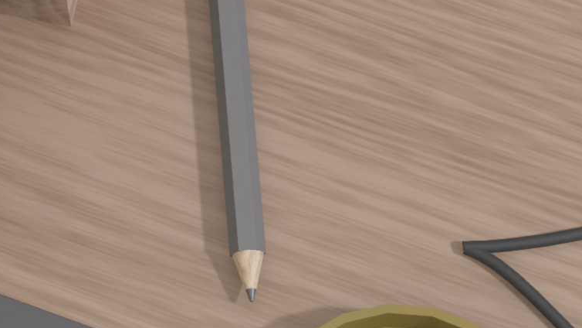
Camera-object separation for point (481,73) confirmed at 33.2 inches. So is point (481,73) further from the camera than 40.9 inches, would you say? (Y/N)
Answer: N.
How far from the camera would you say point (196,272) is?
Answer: 32.4 inches.
